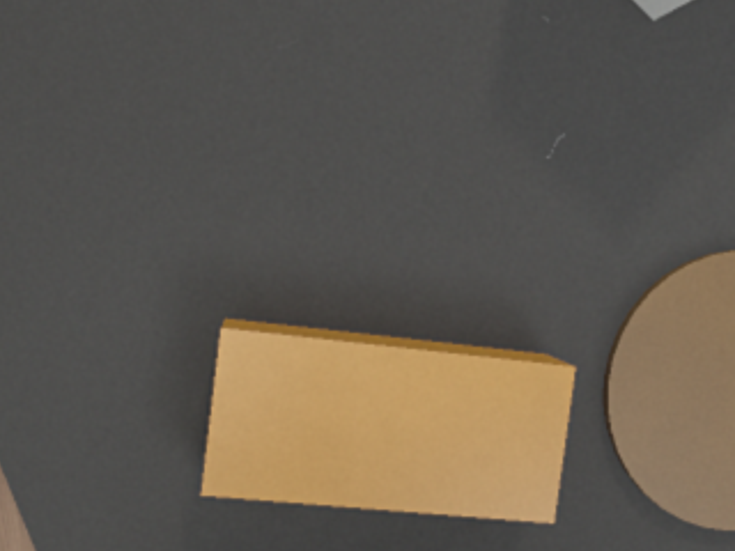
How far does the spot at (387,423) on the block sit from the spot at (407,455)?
Approximately 1 centimetre
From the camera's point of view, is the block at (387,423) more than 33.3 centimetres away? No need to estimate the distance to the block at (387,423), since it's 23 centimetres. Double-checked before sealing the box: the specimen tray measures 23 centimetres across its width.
Nope
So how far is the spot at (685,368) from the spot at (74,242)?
Approximately 17.8 centimetres
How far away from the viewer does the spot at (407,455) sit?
Approximately 23.1 centimetres
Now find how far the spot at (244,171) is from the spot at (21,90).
Approximately 6.1 centimetres
